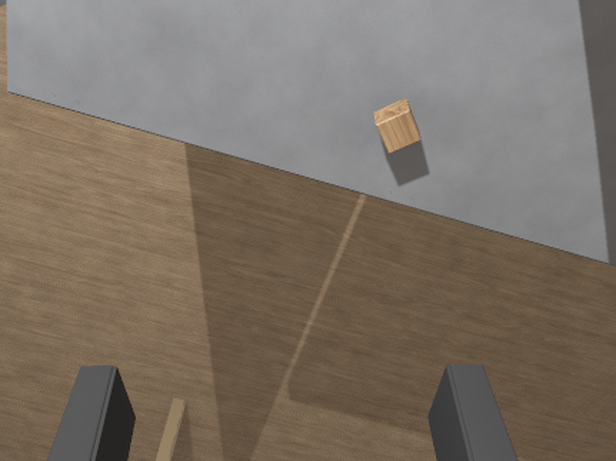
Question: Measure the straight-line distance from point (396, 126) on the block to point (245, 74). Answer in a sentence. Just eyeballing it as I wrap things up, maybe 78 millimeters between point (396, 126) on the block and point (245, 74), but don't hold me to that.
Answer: The straight-line distance between point (396, 126) on the block and point (245, 74) is 105 millimeters.

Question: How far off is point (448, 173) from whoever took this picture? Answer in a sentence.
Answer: Measured from the camera, point (448, 173) is 420 millimeters away.

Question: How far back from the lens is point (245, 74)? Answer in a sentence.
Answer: Point (245, 74) has a depth from the camera of 386 millimeters.

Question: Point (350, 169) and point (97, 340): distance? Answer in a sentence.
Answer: Measured point to point, point (350, 169) and point (97, 340) are 1544 millimeters apart.

